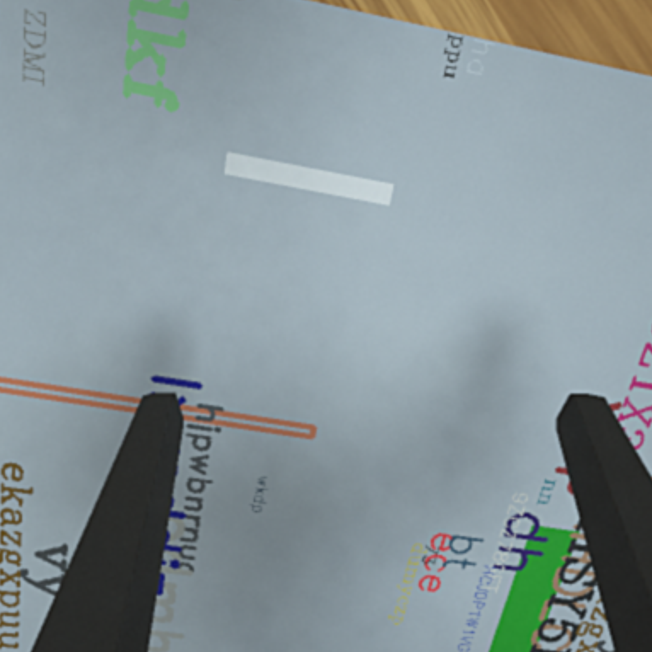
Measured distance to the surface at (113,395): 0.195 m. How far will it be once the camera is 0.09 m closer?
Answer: 0.105 m
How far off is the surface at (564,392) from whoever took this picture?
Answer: 0.203 m
